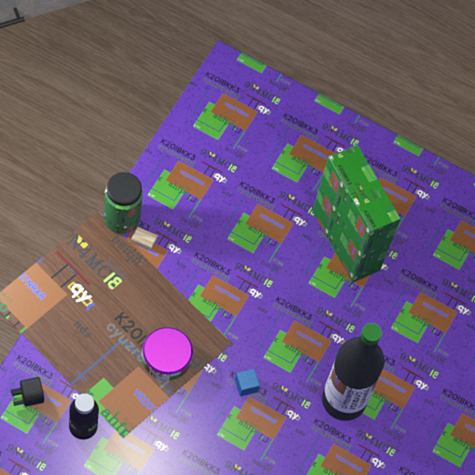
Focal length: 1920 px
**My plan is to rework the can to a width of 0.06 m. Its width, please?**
0.08 m

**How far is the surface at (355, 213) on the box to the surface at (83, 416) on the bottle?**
0.56 m

